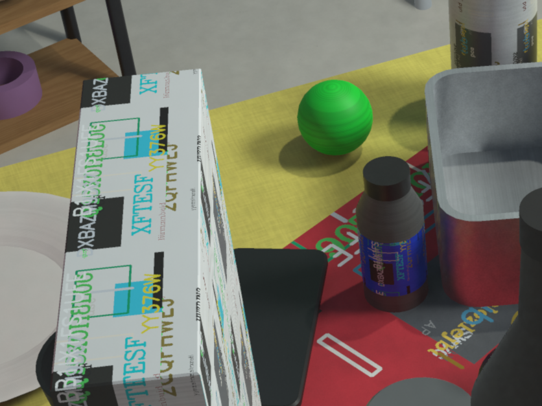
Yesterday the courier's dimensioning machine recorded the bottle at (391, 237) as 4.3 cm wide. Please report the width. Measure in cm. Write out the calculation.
Real size ≈ 4.3 cm (given)
Answer: 4.3 cm
